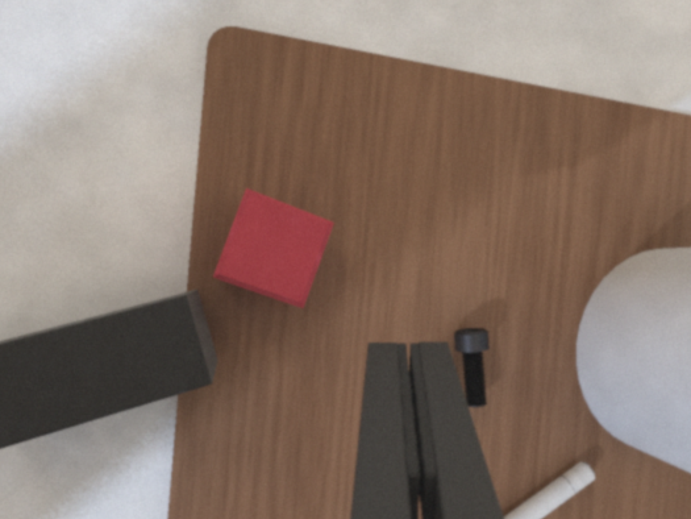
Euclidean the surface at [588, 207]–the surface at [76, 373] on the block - 19 cm
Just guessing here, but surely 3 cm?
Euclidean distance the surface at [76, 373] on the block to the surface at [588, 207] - 19 cm
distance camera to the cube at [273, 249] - 15 cm
